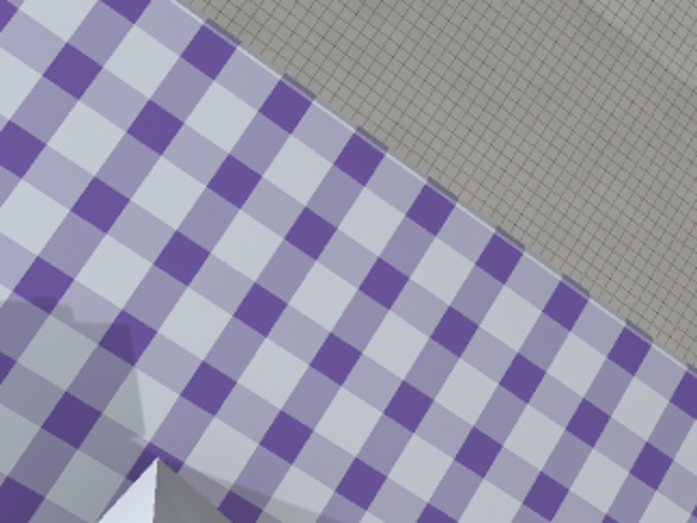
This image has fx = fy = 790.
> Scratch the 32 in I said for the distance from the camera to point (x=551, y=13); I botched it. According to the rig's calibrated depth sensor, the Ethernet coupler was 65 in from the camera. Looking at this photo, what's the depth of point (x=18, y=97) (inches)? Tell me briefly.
The camera sees point (x=18, y=97) at a depth of 7.1 in.
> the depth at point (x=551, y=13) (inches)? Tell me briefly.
Point (x=551, y=13) is at a depth of 35.7 in.
